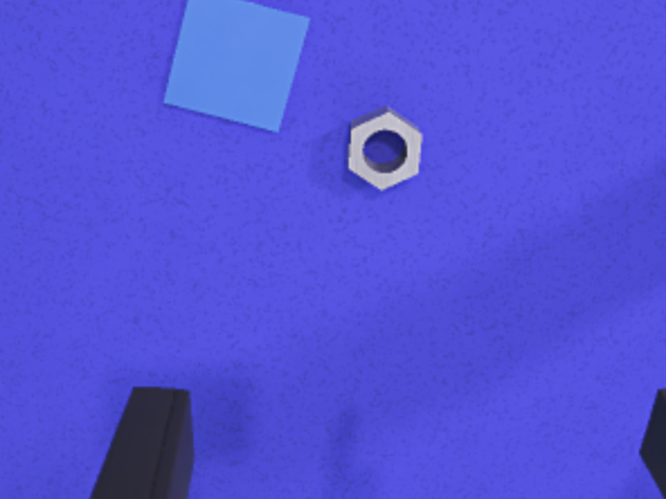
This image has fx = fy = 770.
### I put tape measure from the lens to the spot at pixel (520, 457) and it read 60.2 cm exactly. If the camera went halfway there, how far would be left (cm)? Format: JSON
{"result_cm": 30.1}

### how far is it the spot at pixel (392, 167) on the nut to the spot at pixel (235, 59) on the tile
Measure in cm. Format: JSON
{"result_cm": 12.3}

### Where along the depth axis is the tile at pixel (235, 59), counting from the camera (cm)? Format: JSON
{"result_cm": 47.5}

